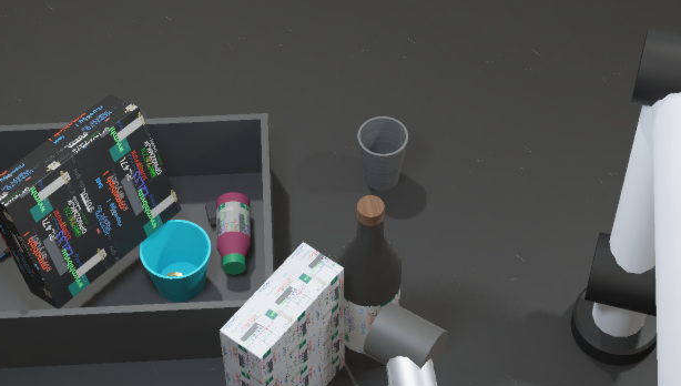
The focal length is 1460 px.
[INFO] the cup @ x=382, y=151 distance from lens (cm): 202
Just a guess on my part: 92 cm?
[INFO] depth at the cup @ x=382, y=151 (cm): 202
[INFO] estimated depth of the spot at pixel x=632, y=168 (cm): 167
